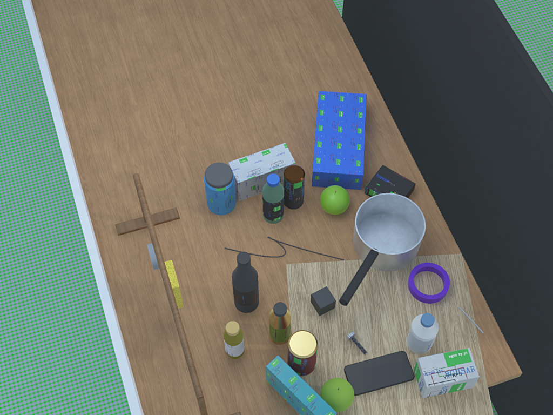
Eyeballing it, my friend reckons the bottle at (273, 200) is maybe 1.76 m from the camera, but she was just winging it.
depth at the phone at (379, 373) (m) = 2.01
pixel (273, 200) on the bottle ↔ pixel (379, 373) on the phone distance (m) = 0.48
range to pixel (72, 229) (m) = 3.27
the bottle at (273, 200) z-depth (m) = 2.12
